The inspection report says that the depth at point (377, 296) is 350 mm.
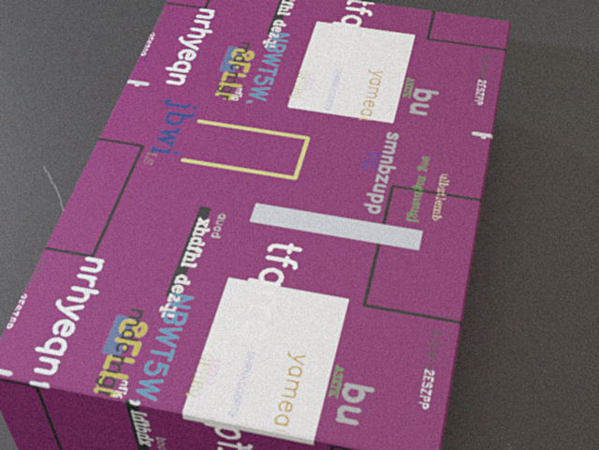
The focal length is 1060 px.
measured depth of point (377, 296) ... 350 mm
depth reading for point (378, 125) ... 401 mm
